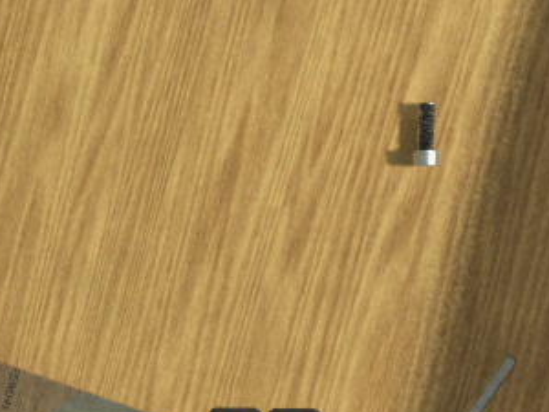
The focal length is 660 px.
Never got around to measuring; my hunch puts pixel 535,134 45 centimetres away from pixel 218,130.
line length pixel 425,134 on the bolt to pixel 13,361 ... 24.9 centimetres.
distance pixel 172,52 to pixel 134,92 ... 2.9 centimetres.
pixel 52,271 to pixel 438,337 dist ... 20.4 centimetres.
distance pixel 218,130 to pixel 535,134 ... 15.3 centimetres.
